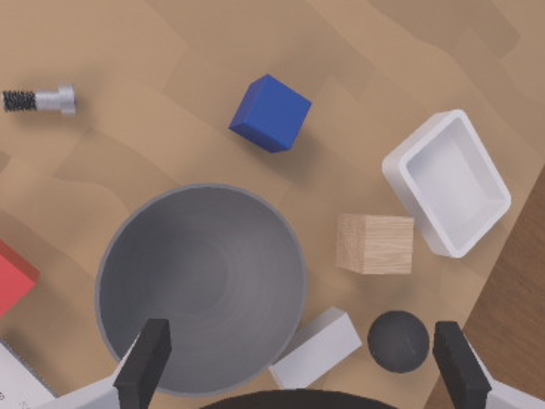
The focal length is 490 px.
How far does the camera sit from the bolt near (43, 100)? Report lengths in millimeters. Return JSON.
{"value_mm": 350}
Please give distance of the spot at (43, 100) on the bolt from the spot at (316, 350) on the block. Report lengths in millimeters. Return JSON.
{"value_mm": 289}
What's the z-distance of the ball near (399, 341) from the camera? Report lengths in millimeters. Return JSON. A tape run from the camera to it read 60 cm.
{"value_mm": 600}
